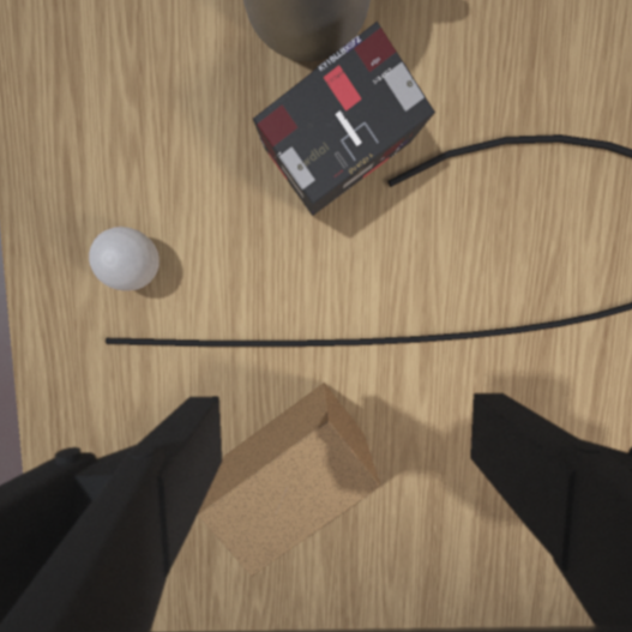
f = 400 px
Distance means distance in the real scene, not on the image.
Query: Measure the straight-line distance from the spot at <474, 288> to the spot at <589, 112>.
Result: 13.4 centimetres
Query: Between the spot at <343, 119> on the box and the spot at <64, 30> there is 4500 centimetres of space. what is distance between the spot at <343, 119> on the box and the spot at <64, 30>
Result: Roughly 19.4 centimetres. The 4500 centimetres figure must have the wrong number or unit.
